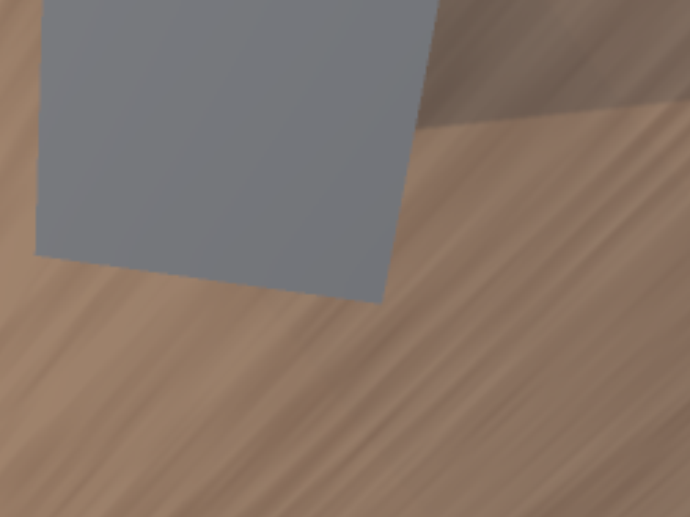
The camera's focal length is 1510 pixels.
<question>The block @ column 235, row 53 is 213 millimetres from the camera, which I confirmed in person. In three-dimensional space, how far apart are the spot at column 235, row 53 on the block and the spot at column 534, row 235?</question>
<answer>The segment joining the spot at column 235, row 53 on the block and the spot at column 534, row 235 has a length of 97 millimetres.</answer>
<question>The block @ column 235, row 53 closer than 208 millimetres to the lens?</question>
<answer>No</answer>
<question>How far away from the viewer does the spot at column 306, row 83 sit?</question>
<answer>The z-distance from the camera to the spot at column 306, row 83 is 215 millimetres.</answer>
